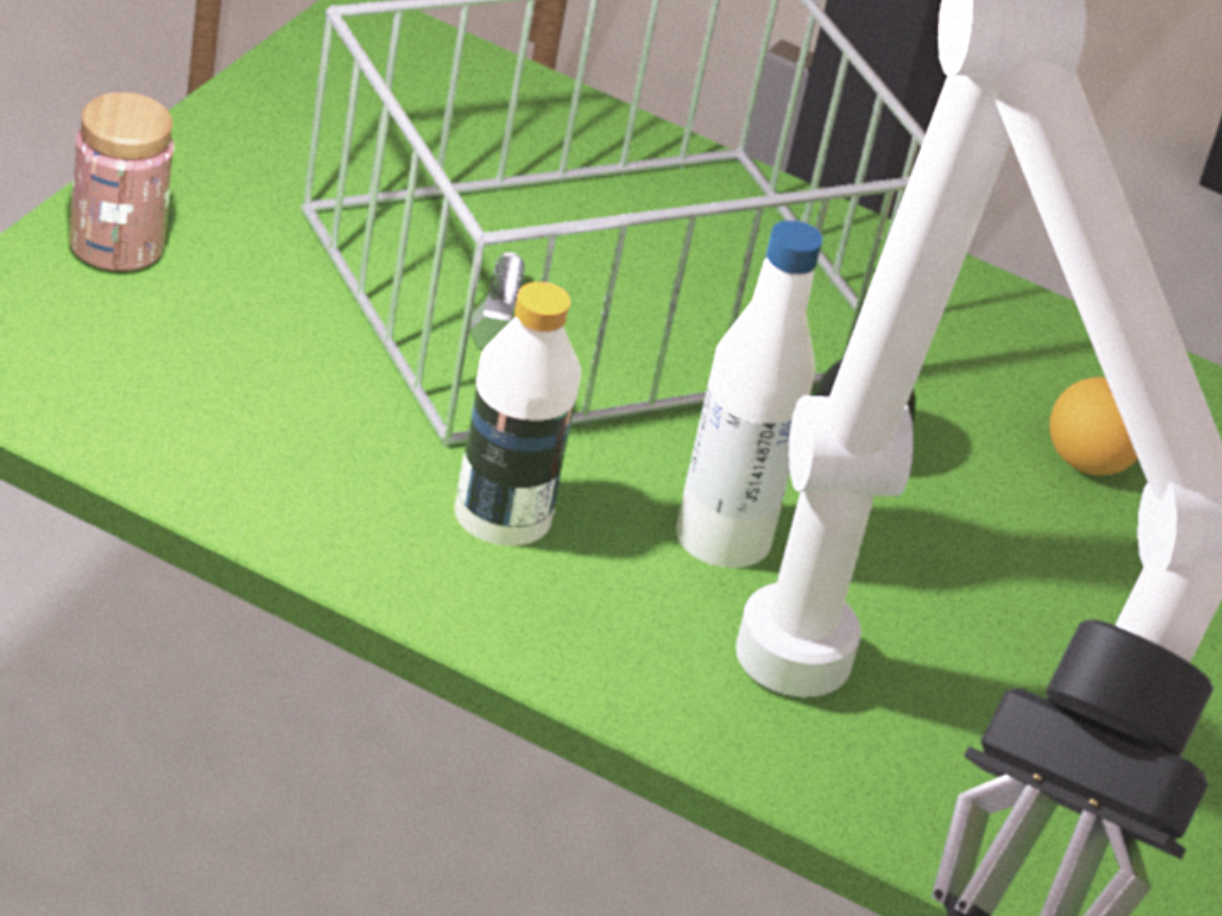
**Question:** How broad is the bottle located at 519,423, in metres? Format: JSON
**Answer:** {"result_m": 0.06}

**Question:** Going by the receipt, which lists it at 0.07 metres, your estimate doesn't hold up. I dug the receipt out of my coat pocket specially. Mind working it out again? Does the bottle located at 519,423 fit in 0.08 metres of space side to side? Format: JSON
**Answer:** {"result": true}

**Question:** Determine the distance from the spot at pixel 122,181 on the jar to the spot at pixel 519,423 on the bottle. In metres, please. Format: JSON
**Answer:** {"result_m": 0.41}

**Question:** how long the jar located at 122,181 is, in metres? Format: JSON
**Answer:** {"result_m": 0.14}

